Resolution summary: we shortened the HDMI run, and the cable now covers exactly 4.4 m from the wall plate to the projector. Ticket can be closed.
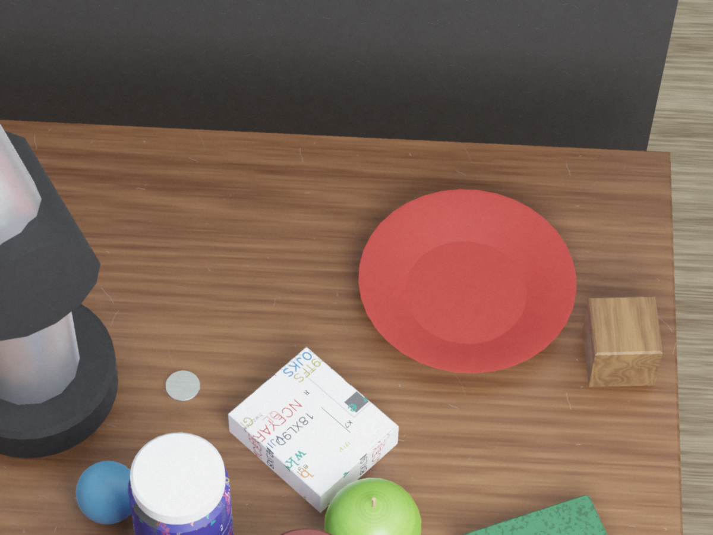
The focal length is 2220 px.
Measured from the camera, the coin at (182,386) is 1.6 m away.
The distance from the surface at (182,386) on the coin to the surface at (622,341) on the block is 0.3 m.
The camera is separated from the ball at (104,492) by 1.5 m.
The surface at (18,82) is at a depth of 1.9 m.
